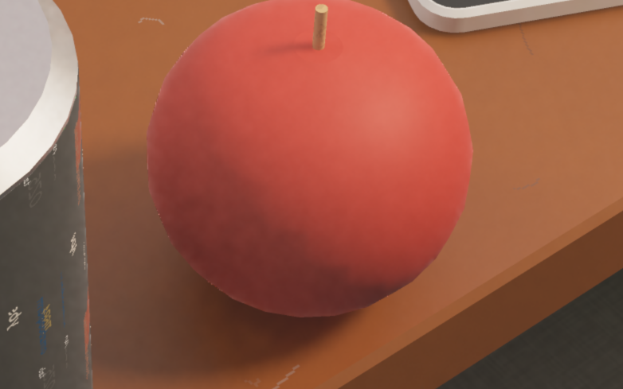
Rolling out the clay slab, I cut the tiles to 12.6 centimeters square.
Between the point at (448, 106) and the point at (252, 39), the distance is 4.2 centimeters.
